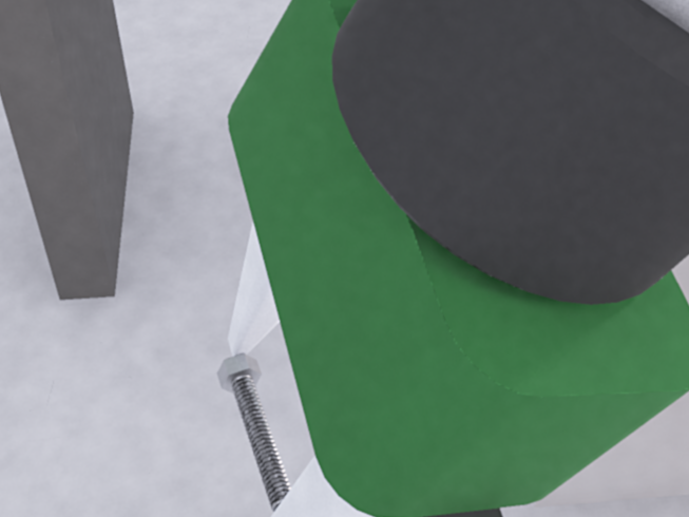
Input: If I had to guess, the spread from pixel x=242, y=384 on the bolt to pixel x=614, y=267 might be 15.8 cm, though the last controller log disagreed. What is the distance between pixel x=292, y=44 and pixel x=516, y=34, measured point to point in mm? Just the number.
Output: 72
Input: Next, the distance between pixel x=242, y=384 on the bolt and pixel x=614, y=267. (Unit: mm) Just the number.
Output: 134
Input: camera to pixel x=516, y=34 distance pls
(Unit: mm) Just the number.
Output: 137
